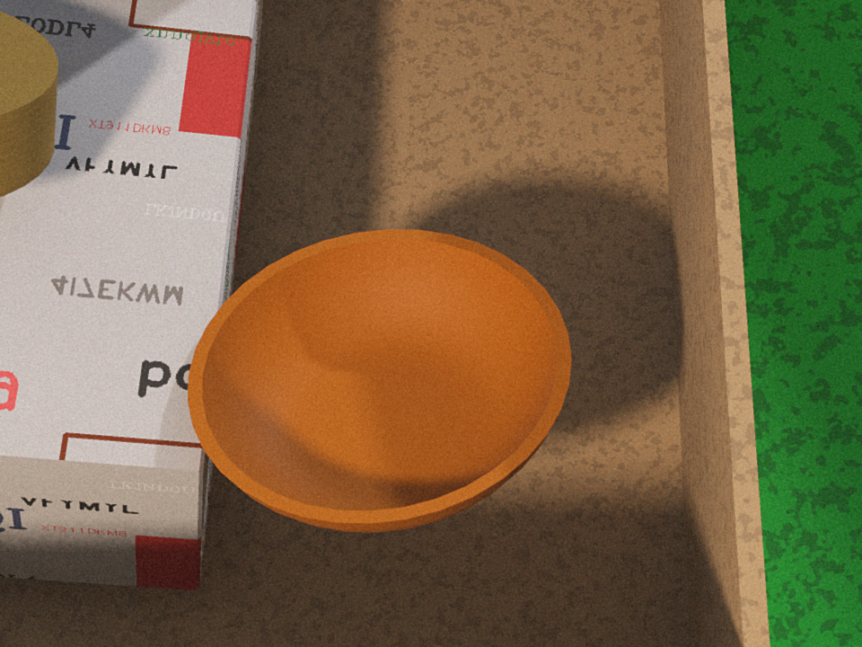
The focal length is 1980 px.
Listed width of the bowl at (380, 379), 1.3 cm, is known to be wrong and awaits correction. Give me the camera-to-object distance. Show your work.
Physical span ~ 7.9 cm
Endpoints: (189, 404), (571, 357)
Apparent span = sqrt((571 - 189)**2 + (404 - 357)**2) = 385 px
Distance = focal length * physical span / apparent span = 1980 * 7.9 / 385 = 40.6 cm
